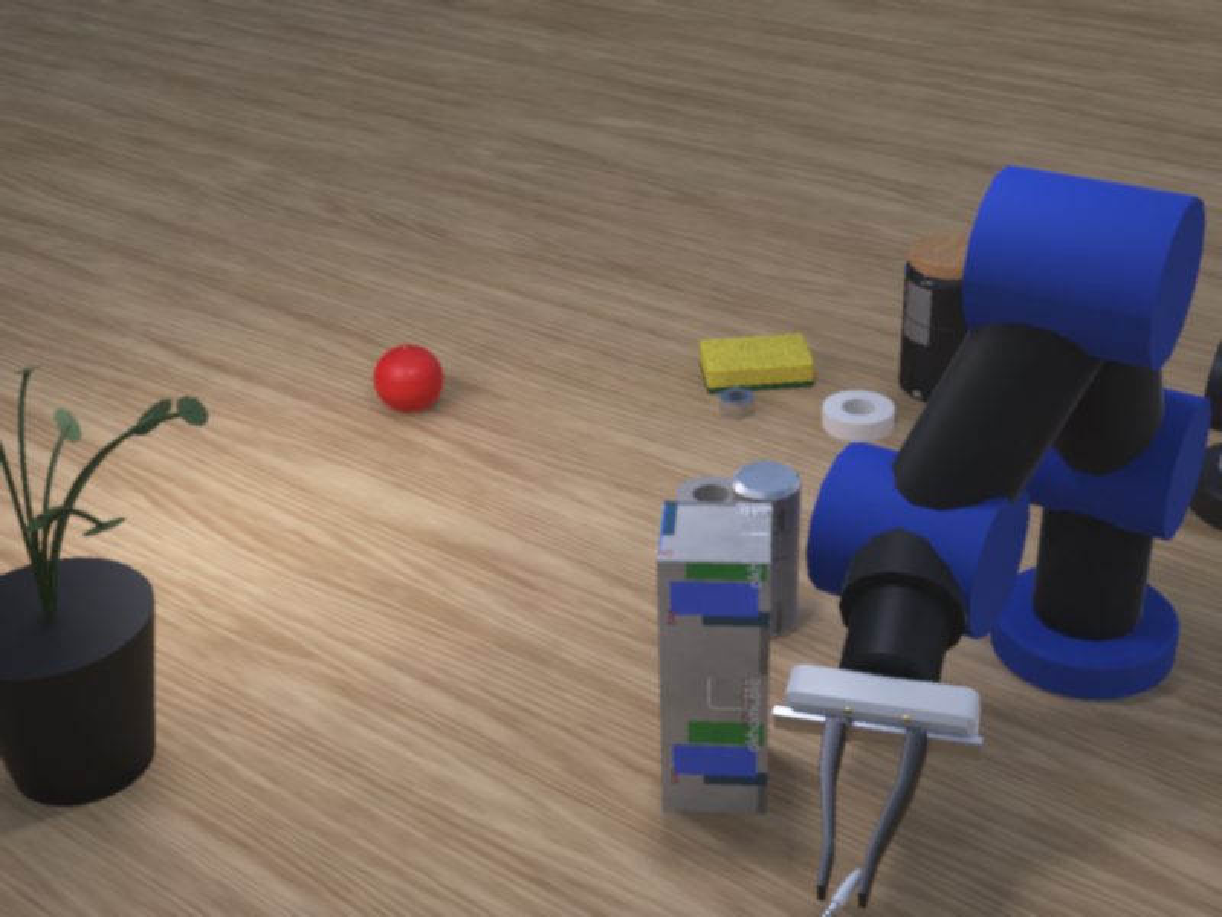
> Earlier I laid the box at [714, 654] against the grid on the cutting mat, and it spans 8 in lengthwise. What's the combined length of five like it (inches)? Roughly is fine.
40 in
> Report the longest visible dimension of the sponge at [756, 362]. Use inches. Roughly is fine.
4 in
